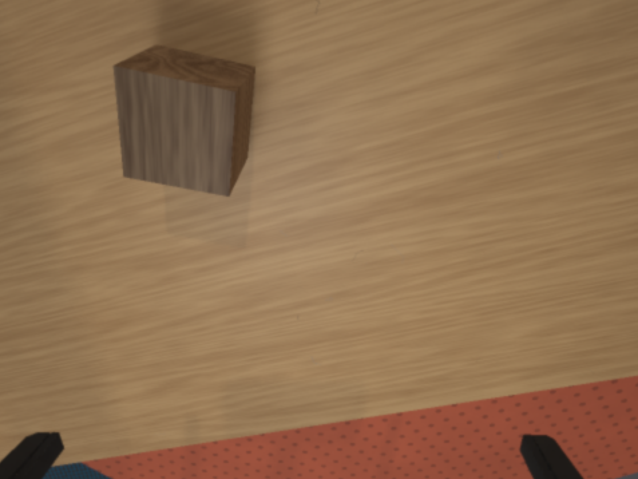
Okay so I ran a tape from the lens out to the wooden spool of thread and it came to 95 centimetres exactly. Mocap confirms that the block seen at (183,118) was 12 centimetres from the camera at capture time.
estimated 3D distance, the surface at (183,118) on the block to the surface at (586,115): 13 centimetres
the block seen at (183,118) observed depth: 12 centimetres
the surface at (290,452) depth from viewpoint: 26 centimetres
